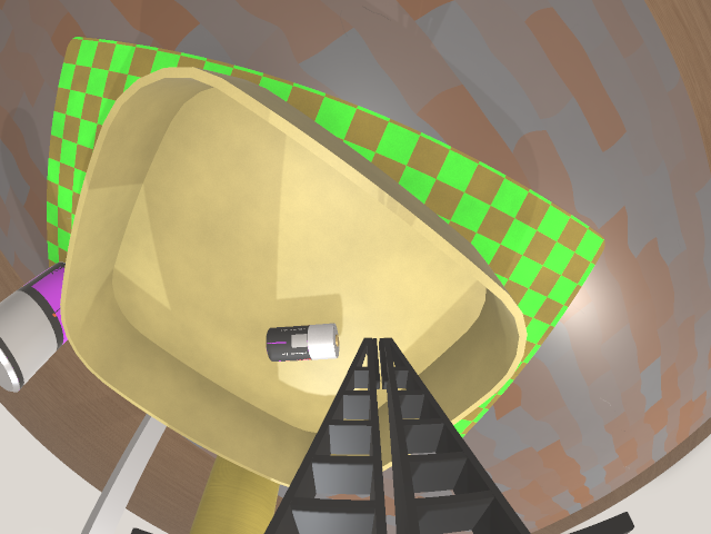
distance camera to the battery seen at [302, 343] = 23 centimeters.
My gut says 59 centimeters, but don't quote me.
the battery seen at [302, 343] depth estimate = 23 centimeters.
